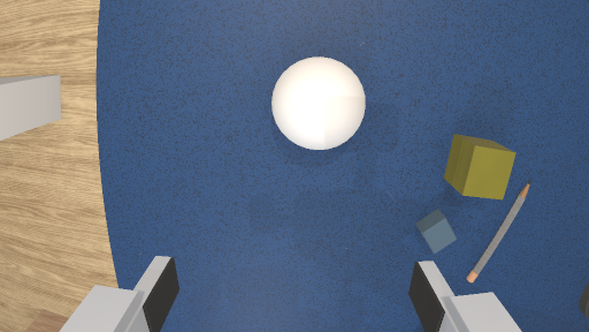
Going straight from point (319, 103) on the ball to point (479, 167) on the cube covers 141 mm.
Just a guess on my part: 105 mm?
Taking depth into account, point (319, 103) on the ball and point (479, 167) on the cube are 141 mm apart.
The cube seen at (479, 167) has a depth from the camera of 245 mm.
